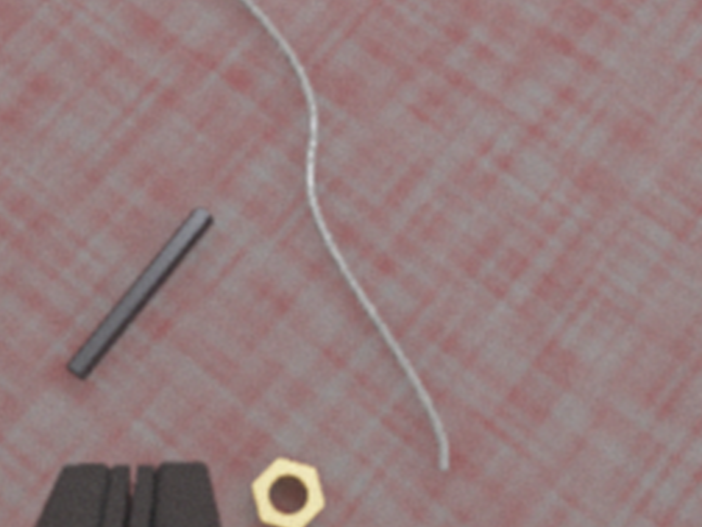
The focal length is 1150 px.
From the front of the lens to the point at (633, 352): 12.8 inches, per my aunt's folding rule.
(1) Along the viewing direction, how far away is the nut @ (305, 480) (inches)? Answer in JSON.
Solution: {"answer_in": 11.7}
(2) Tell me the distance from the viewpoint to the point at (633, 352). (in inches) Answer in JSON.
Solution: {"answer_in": 12.8}
